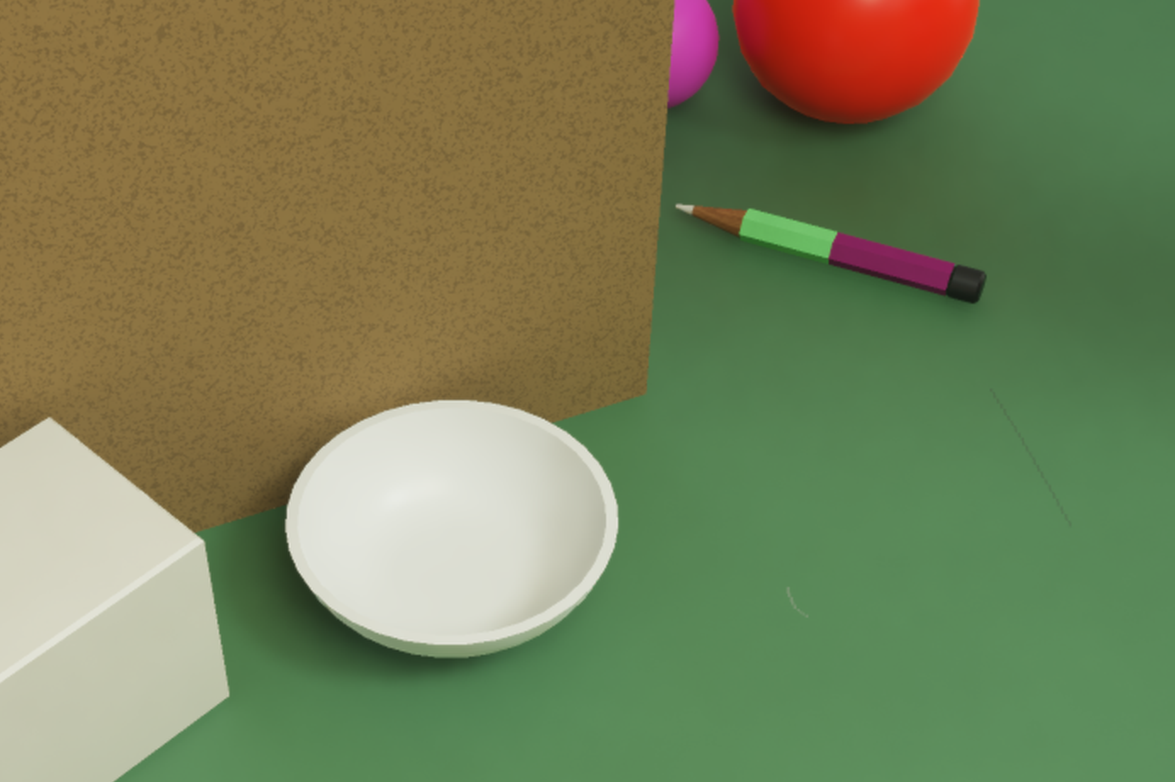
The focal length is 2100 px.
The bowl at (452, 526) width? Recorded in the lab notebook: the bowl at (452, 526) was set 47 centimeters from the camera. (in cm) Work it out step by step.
Depth: about 47.0 cm (from the question)
Edges: (286, 529), (617, 529)
Span in pixels = 617 - 286 = 331 px
True span = depth * span in pixels / focal length = 47.0 * 331 / 2100 = 7.4 cm
